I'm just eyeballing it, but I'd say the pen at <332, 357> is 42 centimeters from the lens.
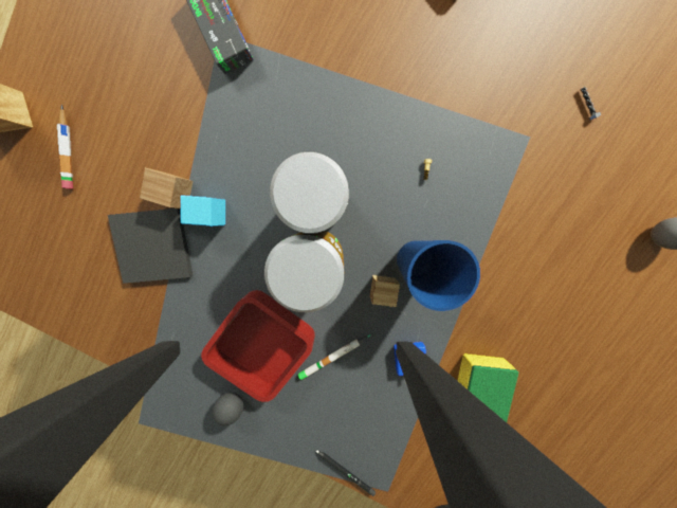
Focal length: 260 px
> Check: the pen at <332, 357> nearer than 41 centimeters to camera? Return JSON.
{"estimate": true}
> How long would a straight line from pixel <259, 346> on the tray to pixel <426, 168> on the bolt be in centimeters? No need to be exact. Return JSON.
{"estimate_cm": 33}
